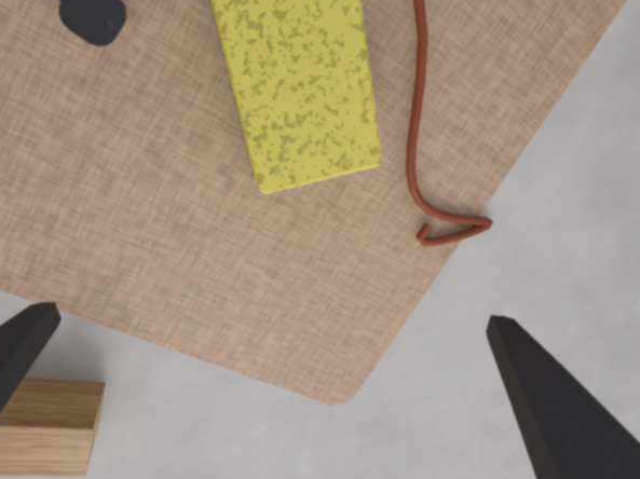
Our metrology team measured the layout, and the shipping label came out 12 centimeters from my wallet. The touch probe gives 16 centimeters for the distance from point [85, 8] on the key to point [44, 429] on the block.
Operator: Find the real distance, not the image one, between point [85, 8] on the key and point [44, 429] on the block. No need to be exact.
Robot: 16 centimeters.
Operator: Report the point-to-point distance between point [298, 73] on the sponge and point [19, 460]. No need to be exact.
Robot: 19 centimeters.
